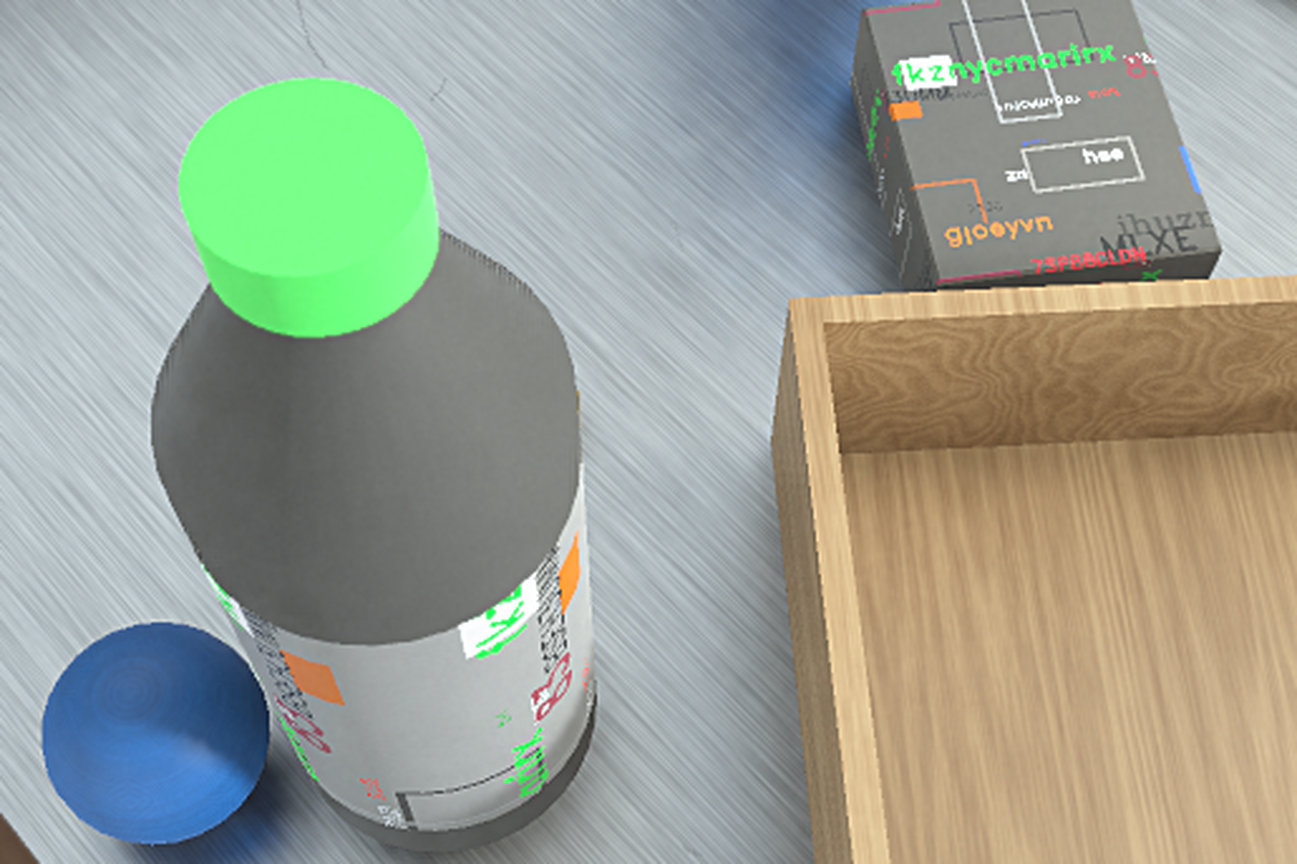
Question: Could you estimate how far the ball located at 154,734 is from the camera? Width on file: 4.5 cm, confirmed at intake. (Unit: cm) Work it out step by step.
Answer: Actual size = 4.5 cm, as given
Edge pixels: (41, 733), (268, 733)
Size in the image = 268 - 41 = 227 px
Focal length ≈ 1790 px
Distance = focal length * actual size / size in the image = 1790 * 4.5 / 227 = 35.5 cm
